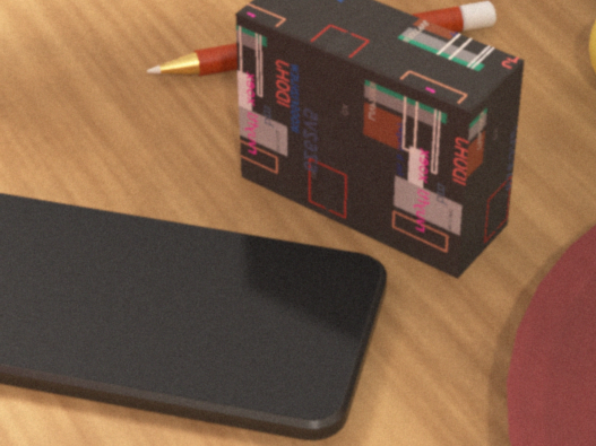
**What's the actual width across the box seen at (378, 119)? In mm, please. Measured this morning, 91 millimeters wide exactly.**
91

